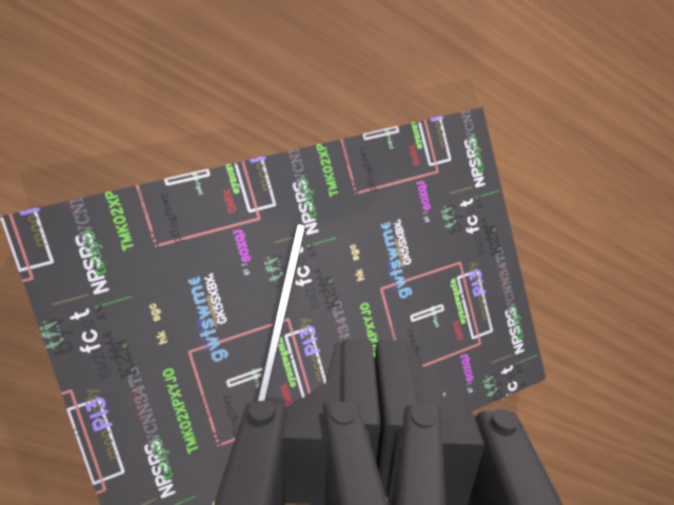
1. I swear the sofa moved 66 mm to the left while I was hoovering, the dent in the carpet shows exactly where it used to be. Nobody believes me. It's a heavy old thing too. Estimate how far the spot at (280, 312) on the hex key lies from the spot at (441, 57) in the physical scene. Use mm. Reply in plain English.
Estimated: 131 mm.
